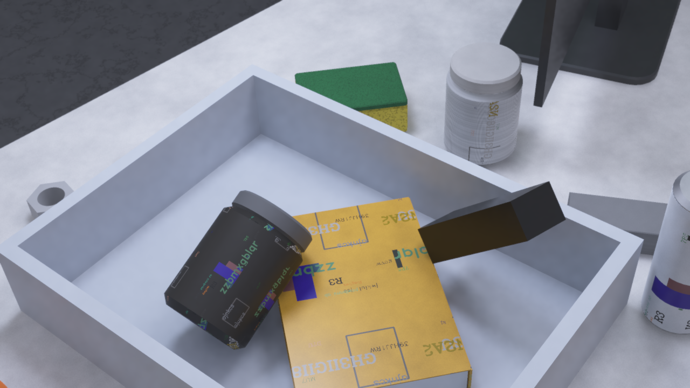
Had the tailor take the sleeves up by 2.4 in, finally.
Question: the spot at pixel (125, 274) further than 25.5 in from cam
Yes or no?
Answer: yes

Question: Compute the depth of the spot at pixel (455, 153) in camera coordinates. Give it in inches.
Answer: 34.5 in

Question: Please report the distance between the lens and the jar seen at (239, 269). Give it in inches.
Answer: 26.8 in

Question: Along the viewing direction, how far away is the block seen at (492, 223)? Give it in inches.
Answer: 26.2 in

